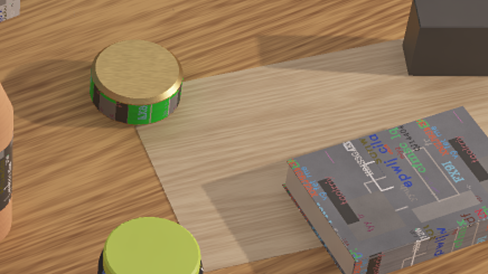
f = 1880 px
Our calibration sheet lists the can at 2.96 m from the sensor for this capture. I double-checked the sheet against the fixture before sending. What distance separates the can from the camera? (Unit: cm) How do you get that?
Distance from the camera ≈ 296.0 cm (your figure)
So the depth is 296.0 cm.
